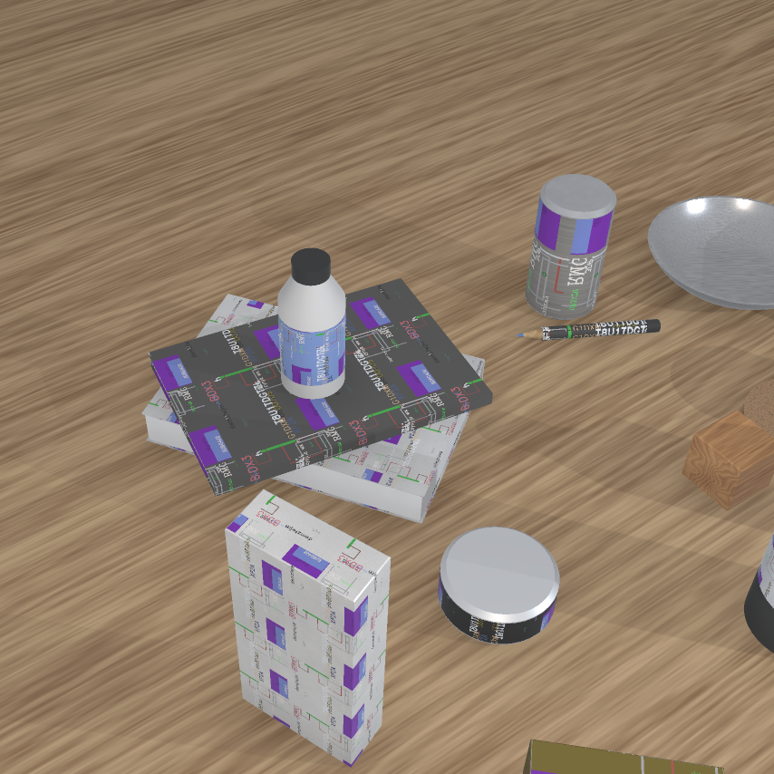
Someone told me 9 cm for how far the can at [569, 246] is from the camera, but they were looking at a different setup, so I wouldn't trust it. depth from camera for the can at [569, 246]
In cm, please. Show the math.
Physical size ≈ 13.3 cm
Edge pixels: (554, 318), (582, 174)
Size in pixels = √((582 − 554)² + (318 − 174)²) = 147 px
Focal length ≈ 1140 px
Depth = focal length × physical size / size in pixels = 1140 × 13.3 / 147 = 103.1 cm
